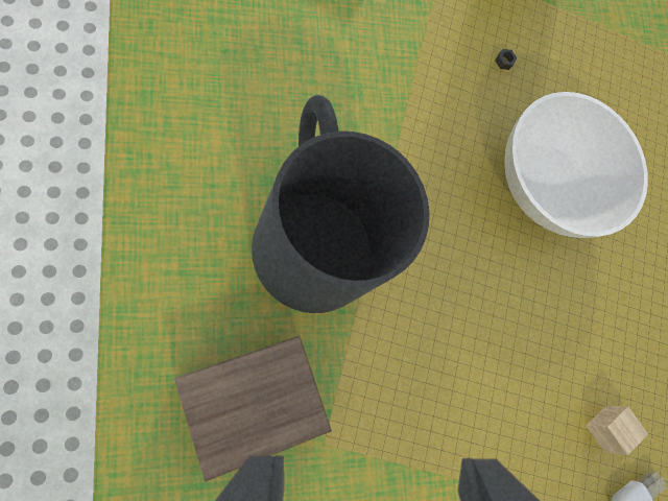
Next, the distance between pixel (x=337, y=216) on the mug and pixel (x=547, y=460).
around 20.5 centimetres
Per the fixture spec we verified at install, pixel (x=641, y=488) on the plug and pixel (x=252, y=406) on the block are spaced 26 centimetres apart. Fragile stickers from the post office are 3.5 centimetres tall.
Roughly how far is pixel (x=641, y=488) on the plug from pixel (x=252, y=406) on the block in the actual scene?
26 centimetres
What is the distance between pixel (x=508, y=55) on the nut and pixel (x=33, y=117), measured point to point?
around 109 centimetres
